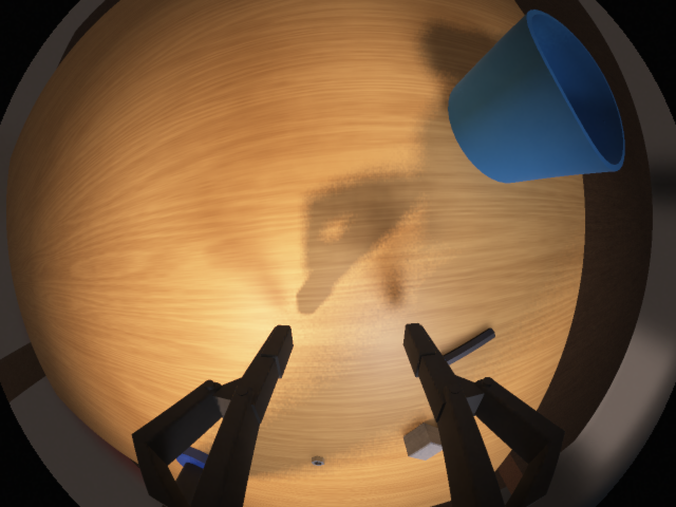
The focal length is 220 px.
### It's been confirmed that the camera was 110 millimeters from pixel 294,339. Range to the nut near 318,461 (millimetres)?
124

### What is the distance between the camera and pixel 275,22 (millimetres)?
80

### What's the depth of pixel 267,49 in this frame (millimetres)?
84

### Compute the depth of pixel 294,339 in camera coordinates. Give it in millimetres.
110

